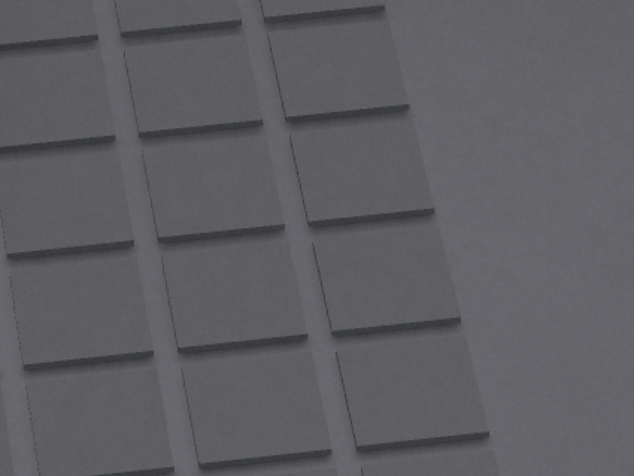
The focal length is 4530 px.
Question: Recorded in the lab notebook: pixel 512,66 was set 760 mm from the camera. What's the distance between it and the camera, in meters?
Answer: 0.76

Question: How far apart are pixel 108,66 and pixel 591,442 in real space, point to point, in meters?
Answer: 0.114

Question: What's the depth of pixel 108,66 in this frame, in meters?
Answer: 0.76

